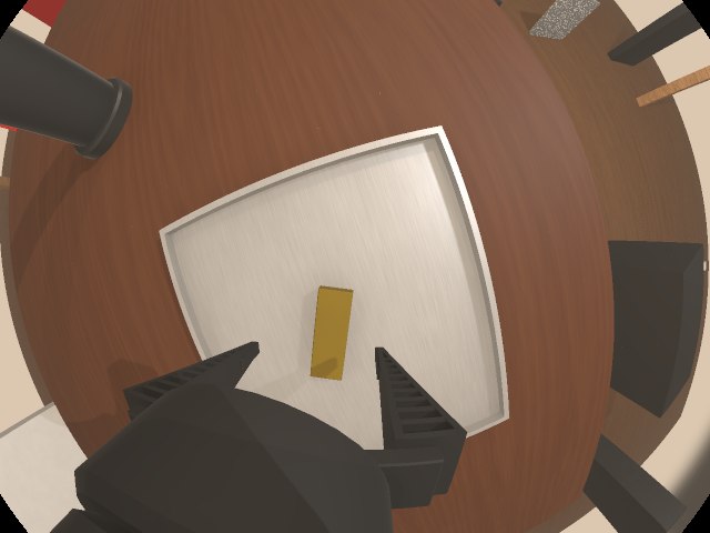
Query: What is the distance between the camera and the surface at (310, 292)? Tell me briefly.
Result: Its depth is about 6.6 inches.
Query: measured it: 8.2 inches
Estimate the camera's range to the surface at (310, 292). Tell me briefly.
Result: Depth: 8.2 inches.
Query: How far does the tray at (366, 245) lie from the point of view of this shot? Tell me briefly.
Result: 8.1 inches.
